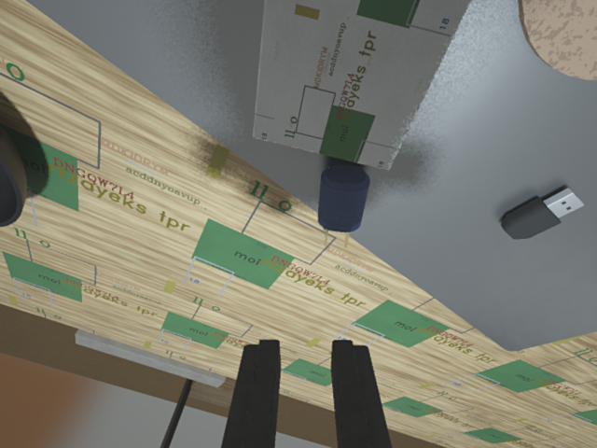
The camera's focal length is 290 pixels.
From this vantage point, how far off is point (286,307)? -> Approximately 26.6 centimeters.
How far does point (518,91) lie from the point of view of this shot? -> Approximately 12.4 centimeters.
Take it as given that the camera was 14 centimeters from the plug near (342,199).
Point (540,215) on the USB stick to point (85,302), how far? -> Approximately 38.7 centimeters.
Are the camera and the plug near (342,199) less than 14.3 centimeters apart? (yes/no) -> Yes.
